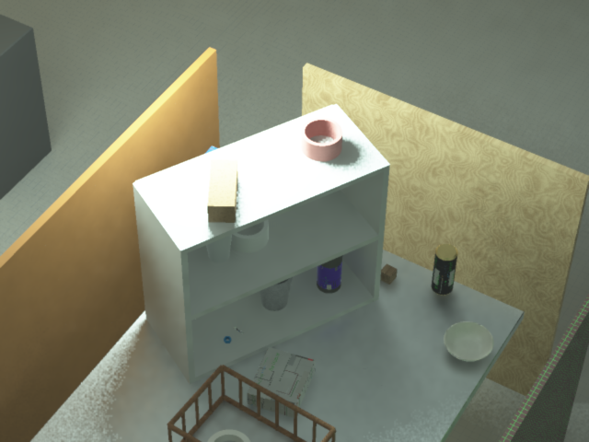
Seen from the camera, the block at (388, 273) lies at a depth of 3.52 m.
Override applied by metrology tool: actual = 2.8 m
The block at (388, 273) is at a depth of 2.8 m.
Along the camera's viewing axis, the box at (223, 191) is 2.42 m out.
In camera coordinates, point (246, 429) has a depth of 2.58 m.
